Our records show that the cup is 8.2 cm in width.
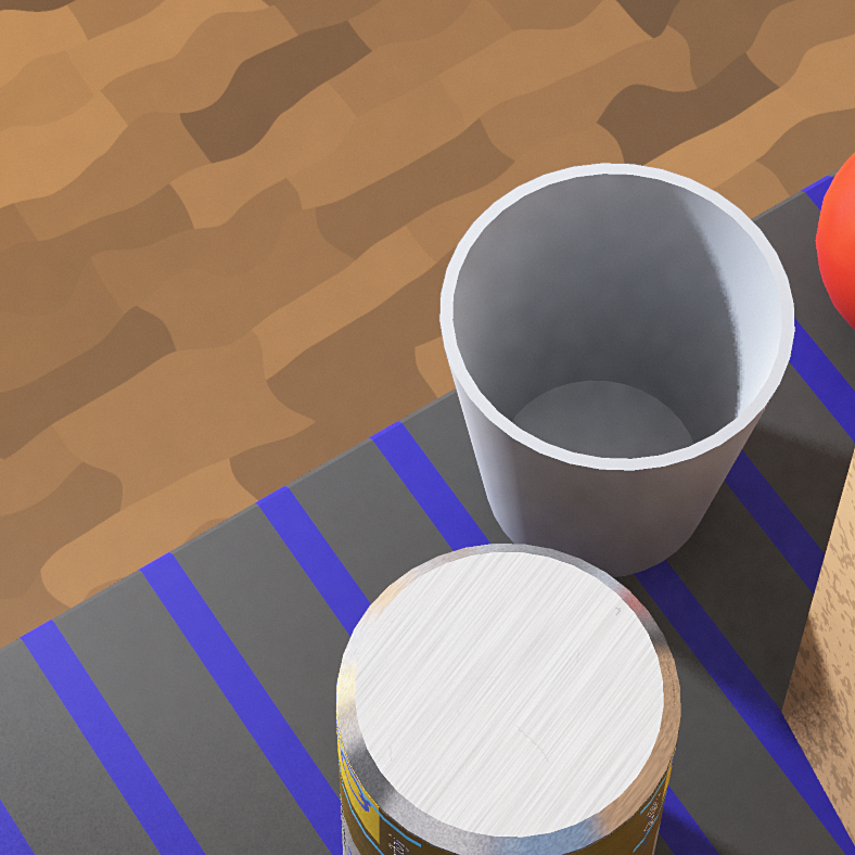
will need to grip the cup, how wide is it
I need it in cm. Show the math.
Real size ≈ 8.2 cm (your figure)
There's nothing to calculate: the width is 8.2 cm.
